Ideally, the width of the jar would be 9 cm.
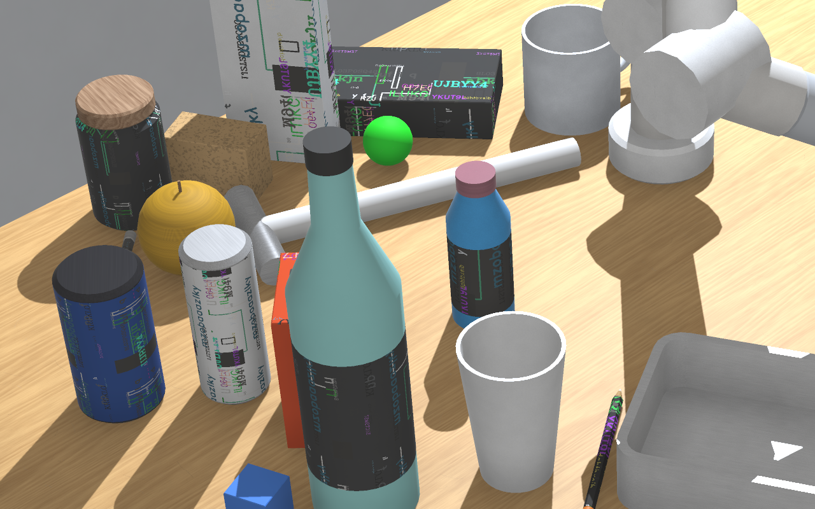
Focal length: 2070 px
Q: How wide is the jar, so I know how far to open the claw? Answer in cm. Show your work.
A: Depth ~ 169.8 cm
Endpoints: (83, 160), (165, 144)
Size in the image = sqrt((165 - 83)**2 + (160 - 144)**2) = 84 px
Real size = depth * size in the image / focal length = 169.8 * 84 / 2070 = 6.9 cm
